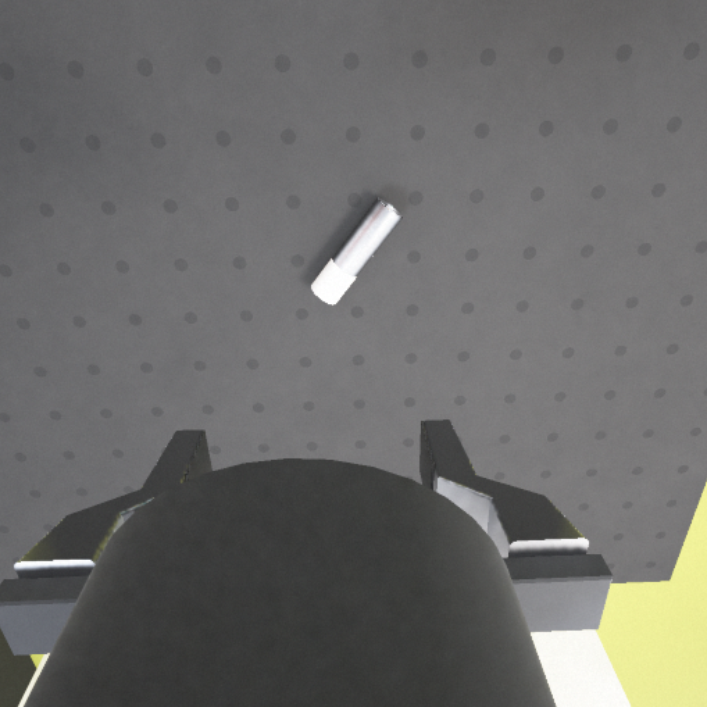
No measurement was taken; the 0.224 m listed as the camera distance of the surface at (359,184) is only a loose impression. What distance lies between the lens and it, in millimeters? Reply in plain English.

Depth: 292 millimetres.

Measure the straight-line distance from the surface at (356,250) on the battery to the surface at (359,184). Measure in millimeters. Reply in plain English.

38 millimetres

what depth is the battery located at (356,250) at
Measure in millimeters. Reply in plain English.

The battery located at (356,250) sits about 292 millimetres away.

